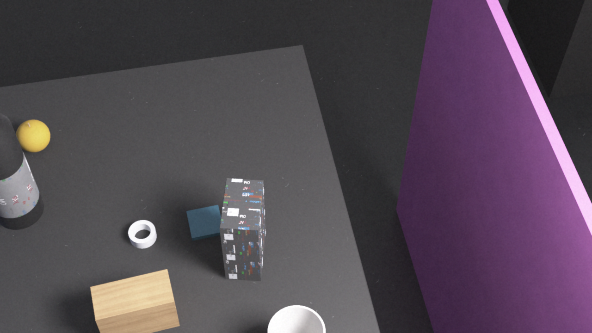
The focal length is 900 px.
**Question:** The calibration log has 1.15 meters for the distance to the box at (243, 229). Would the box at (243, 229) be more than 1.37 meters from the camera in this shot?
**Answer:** no

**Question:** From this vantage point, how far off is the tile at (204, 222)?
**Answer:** Depth: 1.31 meters.

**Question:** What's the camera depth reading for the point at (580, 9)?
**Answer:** The camera is 1.98 meters from the point at (580, 9).

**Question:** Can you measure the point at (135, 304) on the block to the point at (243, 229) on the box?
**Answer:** It comes to 0.17 meters.

